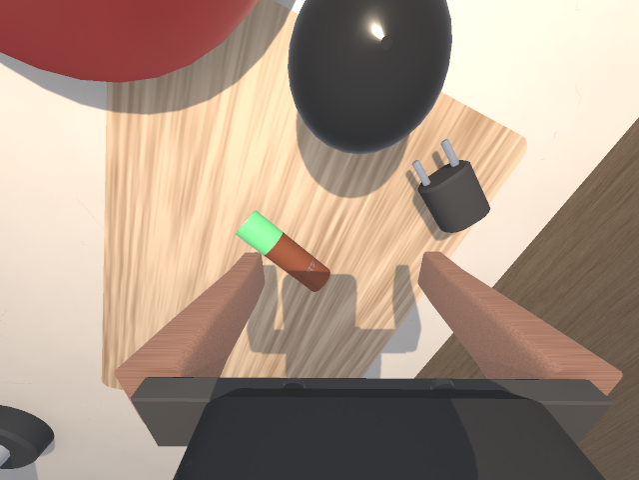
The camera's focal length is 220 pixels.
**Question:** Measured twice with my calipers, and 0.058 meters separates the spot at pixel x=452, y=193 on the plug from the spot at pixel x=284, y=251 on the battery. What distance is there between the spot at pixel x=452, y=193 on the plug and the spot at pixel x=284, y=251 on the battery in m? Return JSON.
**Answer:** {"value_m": 0.058}

